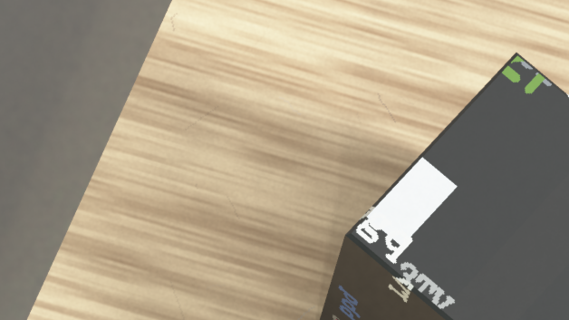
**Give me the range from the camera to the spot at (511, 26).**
roughly 91.7 centimeters

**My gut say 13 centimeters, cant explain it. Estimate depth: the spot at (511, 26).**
roughly 91.7 centimeters

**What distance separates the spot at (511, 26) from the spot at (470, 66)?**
roughly 1.3 centimeters

